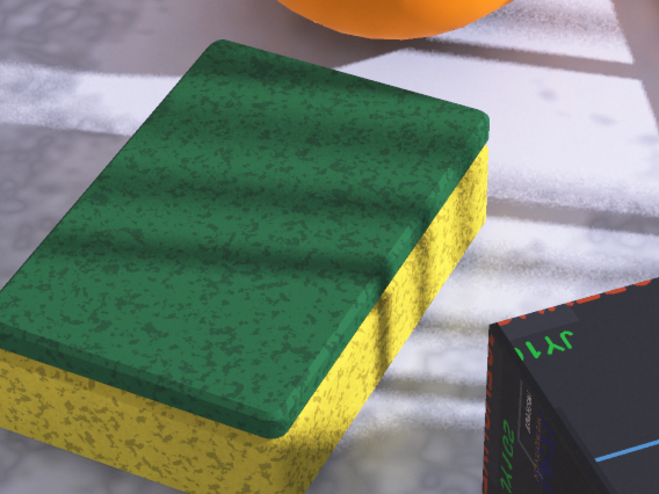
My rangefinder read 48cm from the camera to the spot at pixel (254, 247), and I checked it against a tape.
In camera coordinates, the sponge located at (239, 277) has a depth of 47.4cm.
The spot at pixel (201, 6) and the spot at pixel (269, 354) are 15.4cm apart.
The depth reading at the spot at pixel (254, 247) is 48cm.
